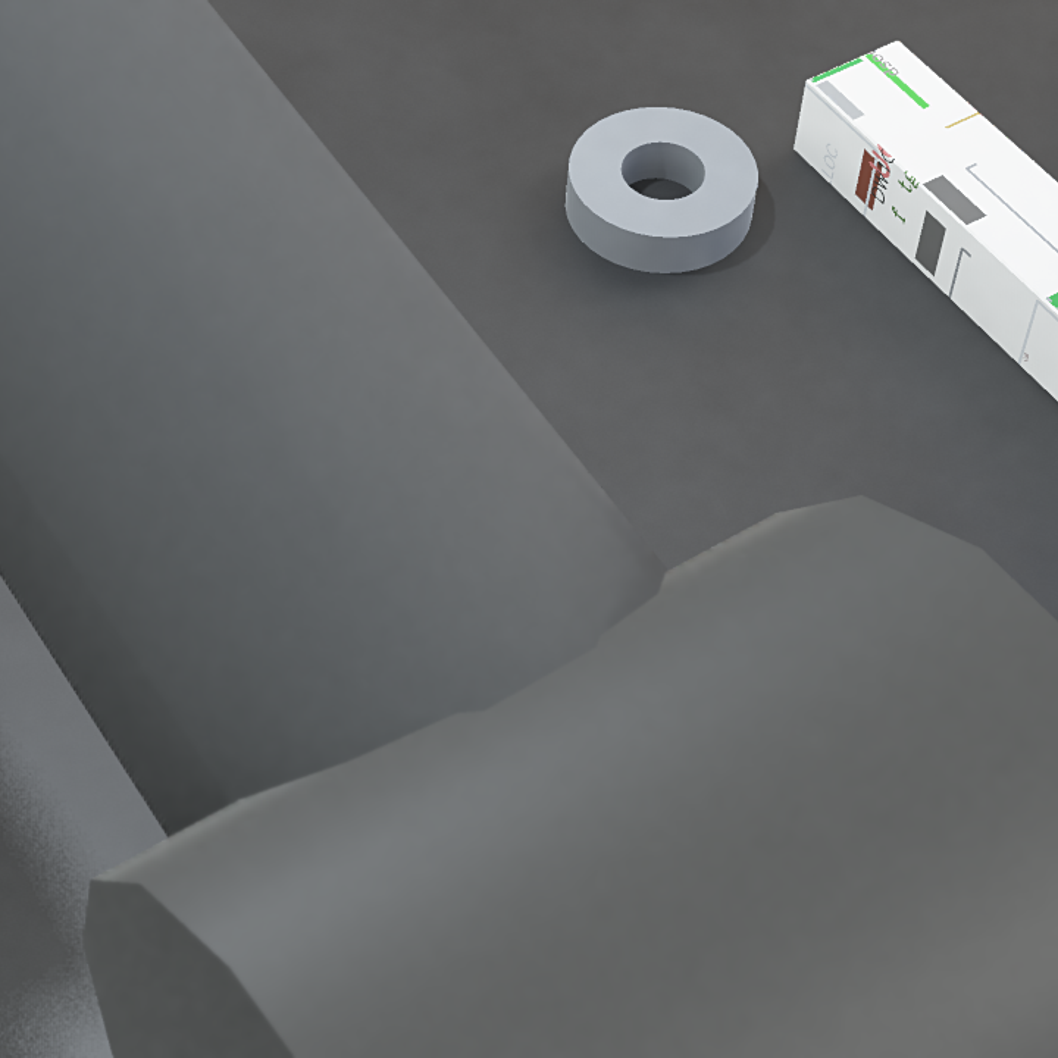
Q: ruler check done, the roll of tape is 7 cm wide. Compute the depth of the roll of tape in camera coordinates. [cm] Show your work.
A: Physical size ≈ 7.0 cm, as given
Edges: (567, 180), (754, 199)
Size in the image = √((754 - 567)² + (199 - 180)²) = 188 px
Focal length ≈ 2770 px
Depth = focal length · physical size / size in the image = 2770 · 7.0 / 188 = 103.1 cm
